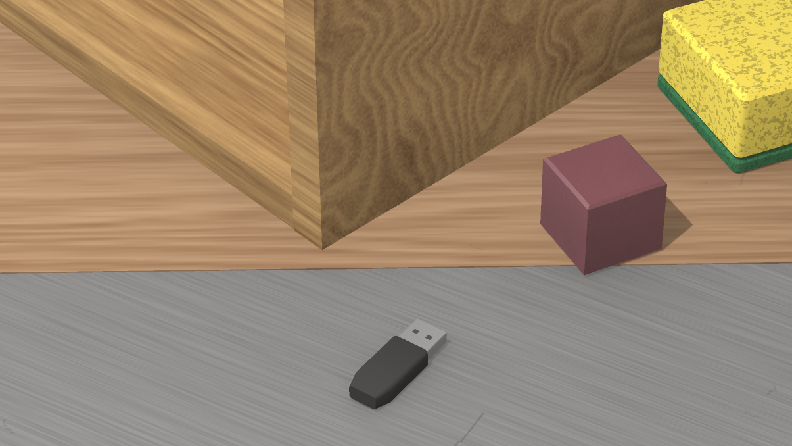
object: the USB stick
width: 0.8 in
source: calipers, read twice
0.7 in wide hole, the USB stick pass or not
no

